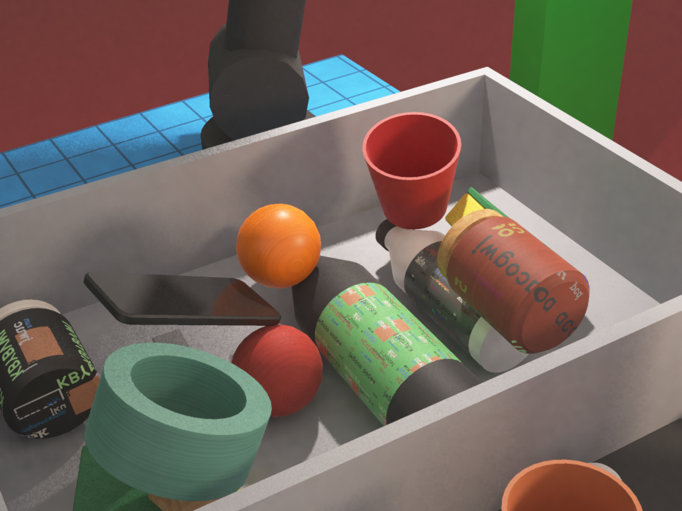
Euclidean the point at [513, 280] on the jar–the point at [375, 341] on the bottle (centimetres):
11.5
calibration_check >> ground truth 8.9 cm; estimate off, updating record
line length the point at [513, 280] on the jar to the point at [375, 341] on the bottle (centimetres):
8.9
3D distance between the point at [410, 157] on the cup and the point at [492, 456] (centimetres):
27.1
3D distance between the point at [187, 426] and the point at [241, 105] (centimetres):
41
